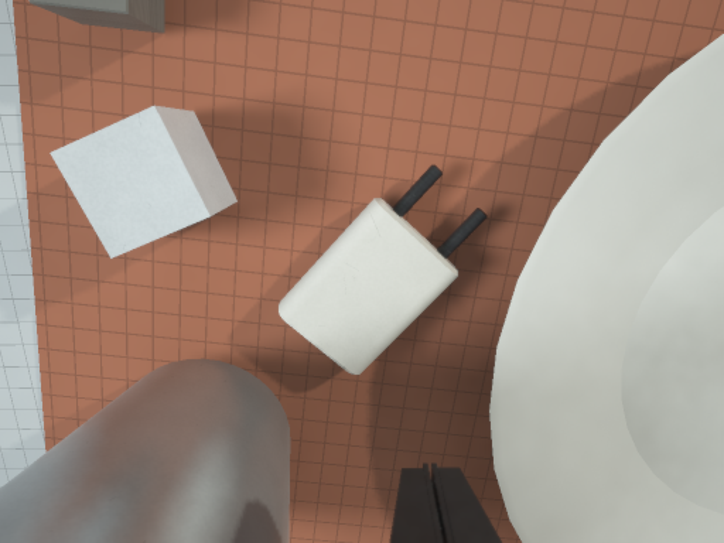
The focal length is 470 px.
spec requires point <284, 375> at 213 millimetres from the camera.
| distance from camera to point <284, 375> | 164 millimetres |
